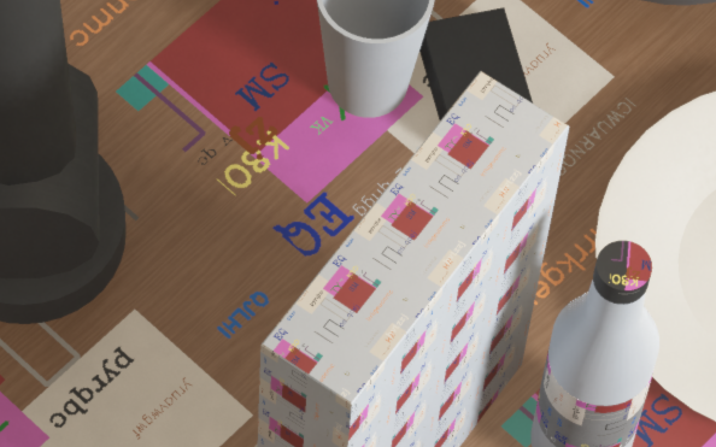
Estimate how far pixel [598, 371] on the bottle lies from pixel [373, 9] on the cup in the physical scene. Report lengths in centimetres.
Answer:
33
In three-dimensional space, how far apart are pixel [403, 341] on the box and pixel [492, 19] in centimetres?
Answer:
44
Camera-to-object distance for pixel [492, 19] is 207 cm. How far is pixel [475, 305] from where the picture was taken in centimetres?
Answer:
178
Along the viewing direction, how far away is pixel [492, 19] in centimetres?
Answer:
207
